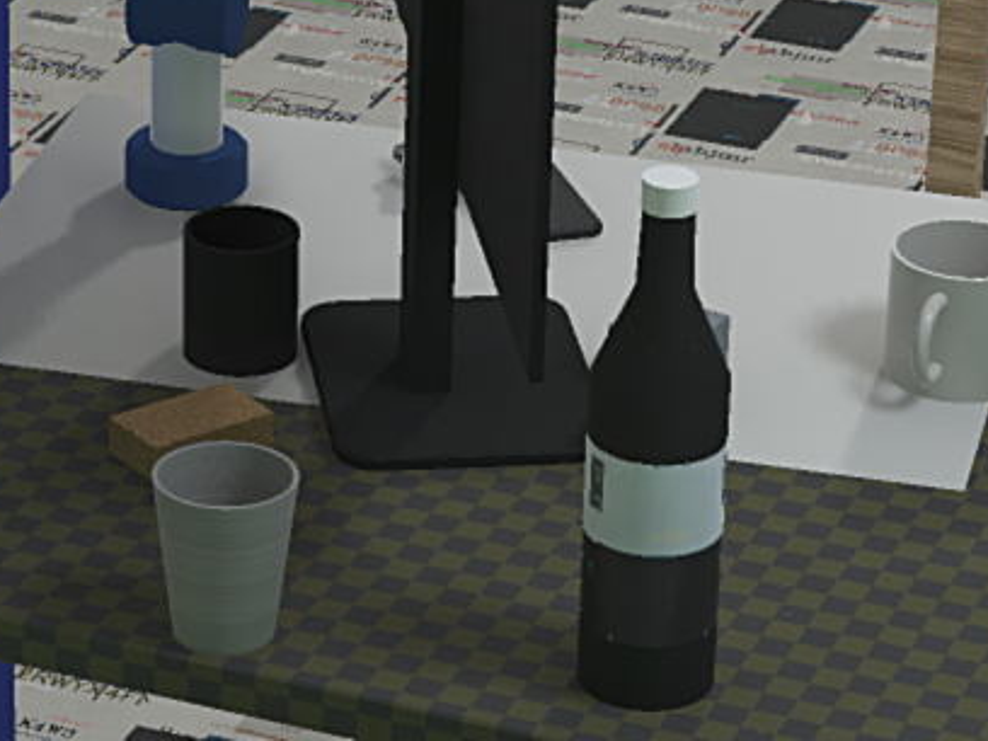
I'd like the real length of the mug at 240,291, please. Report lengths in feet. roughly 0.4ft
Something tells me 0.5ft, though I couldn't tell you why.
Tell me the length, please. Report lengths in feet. roughly 0.4ft
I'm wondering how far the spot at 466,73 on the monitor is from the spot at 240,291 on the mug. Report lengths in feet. roughly 0.7ft
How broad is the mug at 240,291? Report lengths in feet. roughly 0.2ft
